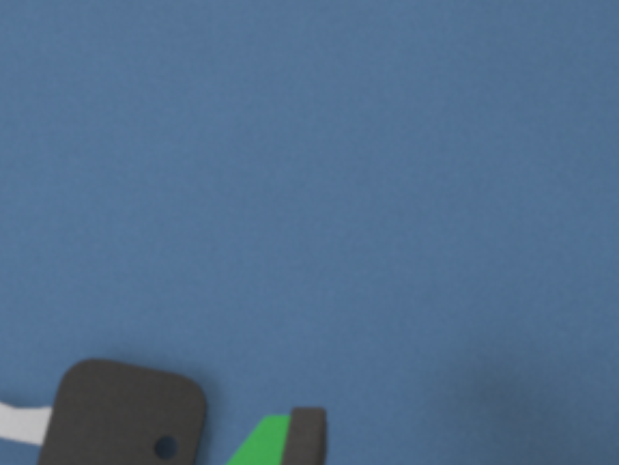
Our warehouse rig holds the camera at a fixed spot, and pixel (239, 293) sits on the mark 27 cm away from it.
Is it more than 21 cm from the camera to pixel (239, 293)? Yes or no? yes
